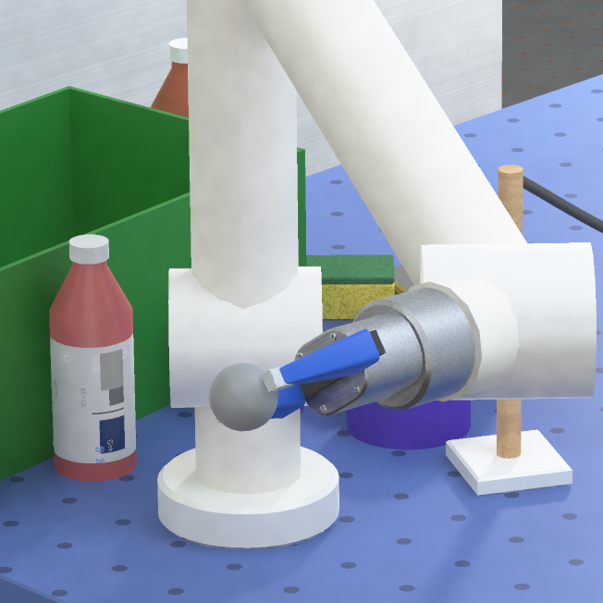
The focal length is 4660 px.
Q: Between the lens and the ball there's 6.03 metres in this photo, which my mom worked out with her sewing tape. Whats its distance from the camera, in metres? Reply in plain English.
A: The answer is 6.03 metres.
